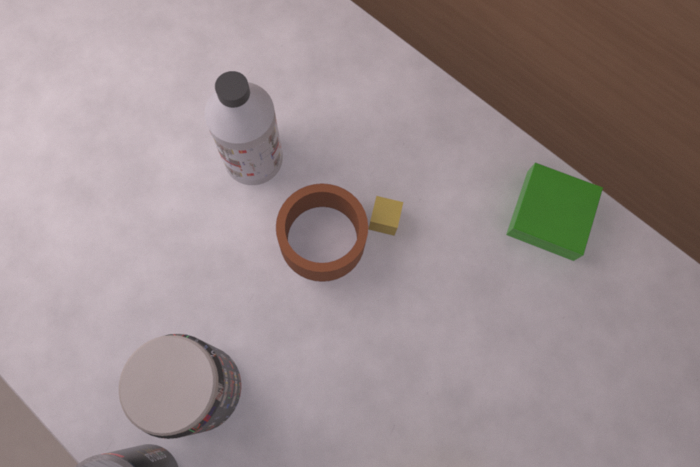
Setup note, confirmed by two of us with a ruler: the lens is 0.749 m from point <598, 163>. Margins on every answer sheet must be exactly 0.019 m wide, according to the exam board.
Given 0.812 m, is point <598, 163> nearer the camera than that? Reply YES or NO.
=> YES.
